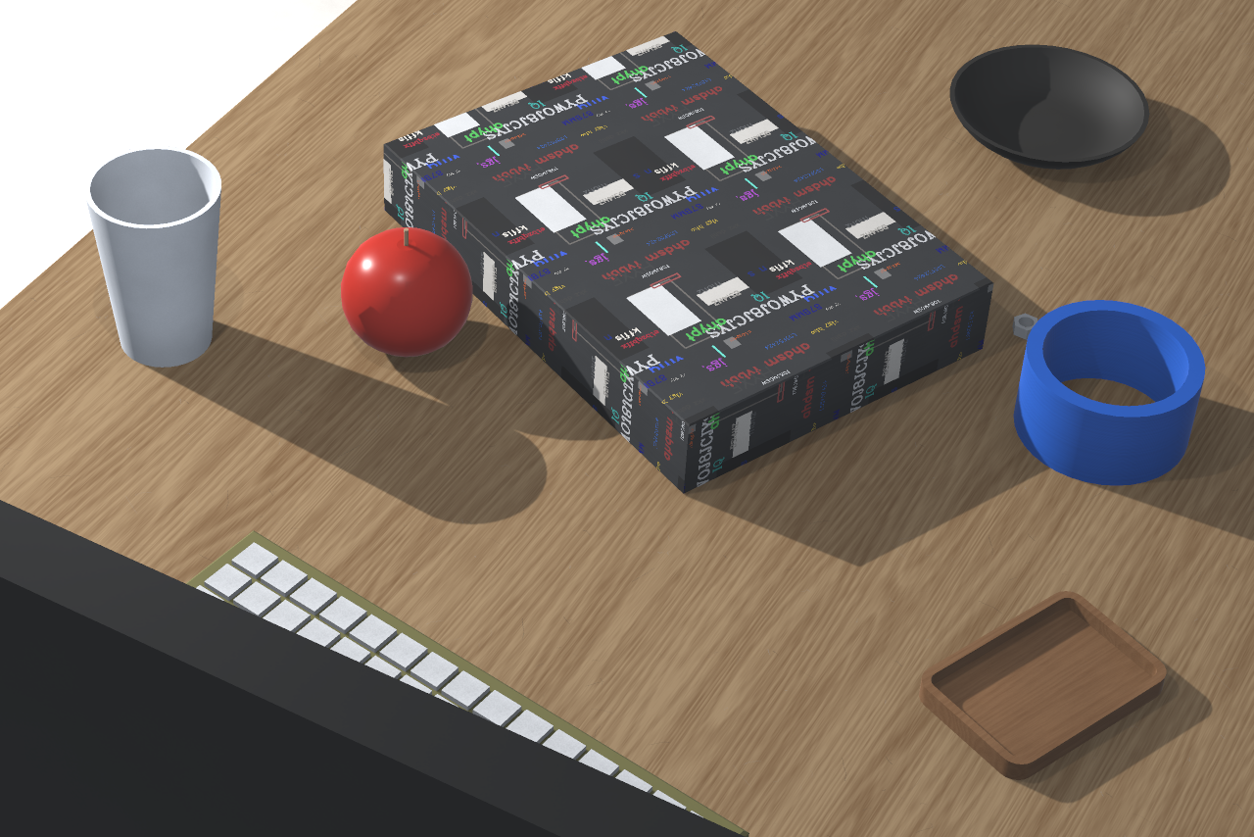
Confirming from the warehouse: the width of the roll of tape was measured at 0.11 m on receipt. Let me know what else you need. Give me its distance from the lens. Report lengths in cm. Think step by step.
Physical size = 11.0 cm (given)
Edge pixels: (1021, 376), (1196, 409)
Size in pixels = √((1196 − 1021)² + (409 − 376)²) = 178 px
Focal length ≈ 2780 px
Depth = focal length × physical size ÷ size in pixels = 2780 × 11.0 ÷ 178 = 171.8 cm
